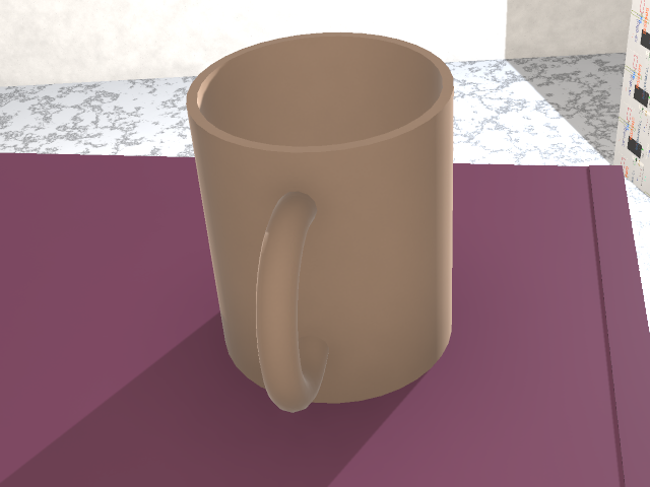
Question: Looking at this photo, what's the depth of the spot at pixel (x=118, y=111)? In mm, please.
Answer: 3460 millimetres

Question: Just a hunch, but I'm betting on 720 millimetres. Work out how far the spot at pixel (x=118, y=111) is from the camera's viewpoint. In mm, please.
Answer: 3460 millimetres

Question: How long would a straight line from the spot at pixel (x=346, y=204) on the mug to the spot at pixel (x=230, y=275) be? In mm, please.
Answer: 48 millimetres

